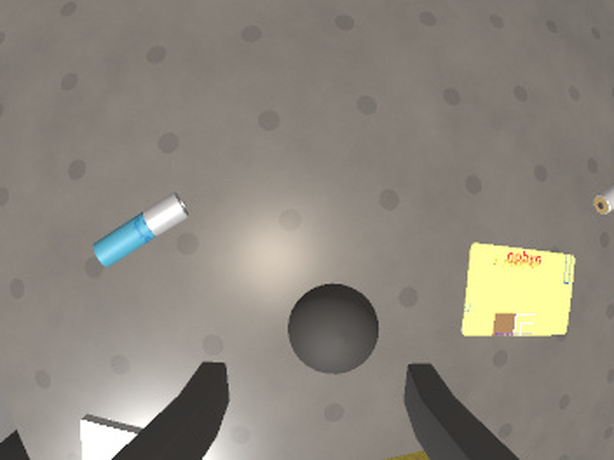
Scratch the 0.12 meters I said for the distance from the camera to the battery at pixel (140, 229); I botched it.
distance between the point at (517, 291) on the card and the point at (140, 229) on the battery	0.214 meters.
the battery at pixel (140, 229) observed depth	0.18 meters.
